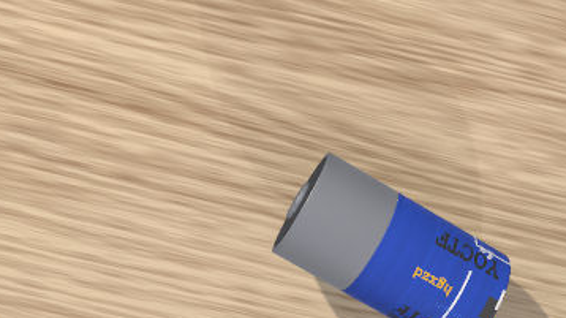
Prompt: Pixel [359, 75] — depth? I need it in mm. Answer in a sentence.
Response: The camera is 214 mm from pixel [359, 75].

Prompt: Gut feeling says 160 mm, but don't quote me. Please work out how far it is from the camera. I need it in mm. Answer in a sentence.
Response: I'd estimate 214 mm.

